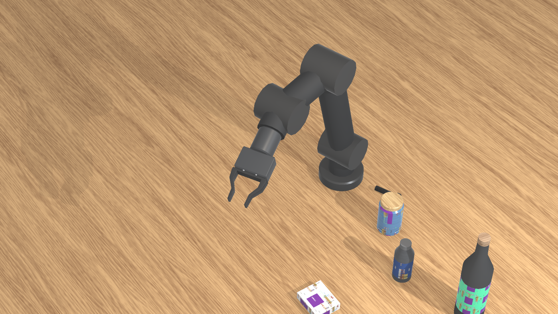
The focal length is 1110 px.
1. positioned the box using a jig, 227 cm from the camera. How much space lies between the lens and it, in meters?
The camera is 2.27 m from the box.
